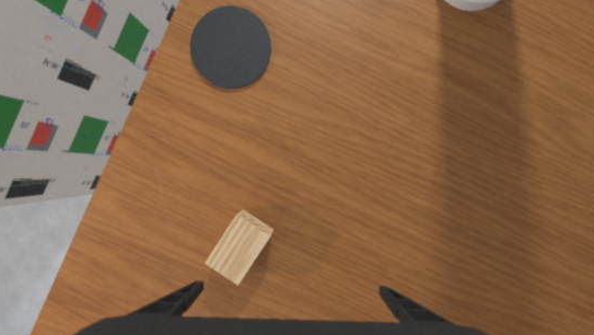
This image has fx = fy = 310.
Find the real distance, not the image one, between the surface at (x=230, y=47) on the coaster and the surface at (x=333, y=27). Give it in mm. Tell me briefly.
It's about 116 mm.
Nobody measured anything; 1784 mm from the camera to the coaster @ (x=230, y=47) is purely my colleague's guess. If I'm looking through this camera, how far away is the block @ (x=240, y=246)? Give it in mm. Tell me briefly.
318 mm or so.
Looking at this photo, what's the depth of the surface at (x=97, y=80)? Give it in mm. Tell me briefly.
778 mm or so.
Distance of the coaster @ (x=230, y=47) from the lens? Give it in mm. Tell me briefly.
Maybe 352 mm.
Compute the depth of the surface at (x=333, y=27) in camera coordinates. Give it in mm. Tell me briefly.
It's about 357 mm away.
